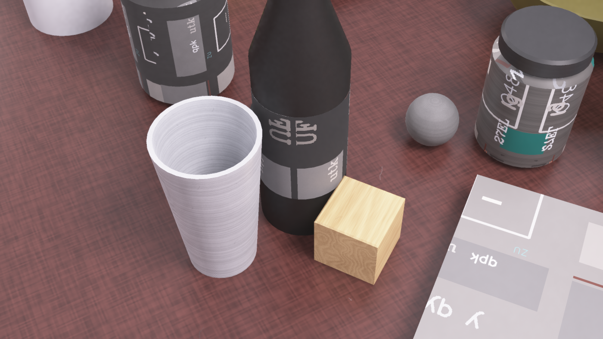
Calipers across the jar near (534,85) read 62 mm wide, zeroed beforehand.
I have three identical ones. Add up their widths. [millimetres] 186
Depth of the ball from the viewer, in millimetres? 513
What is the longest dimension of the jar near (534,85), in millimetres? 109
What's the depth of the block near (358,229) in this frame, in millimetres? 441
